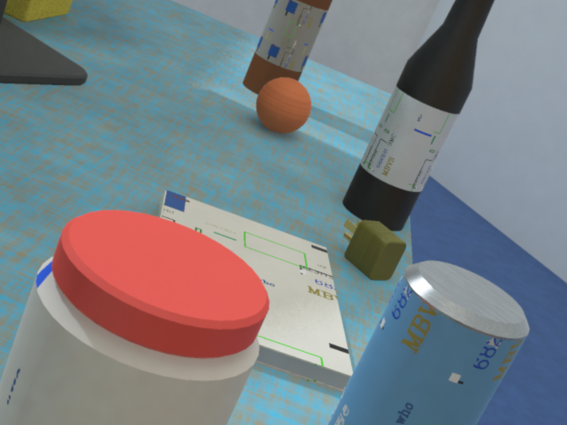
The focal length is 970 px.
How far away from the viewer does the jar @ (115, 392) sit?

0.306 m

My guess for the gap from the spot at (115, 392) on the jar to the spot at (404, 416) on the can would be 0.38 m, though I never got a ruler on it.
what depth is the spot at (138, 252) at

0.332 m

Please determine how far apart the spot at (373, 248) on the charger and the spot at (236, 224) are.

0.108 m

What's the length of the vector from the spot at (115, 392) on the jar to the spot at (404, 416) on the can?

0.122 m

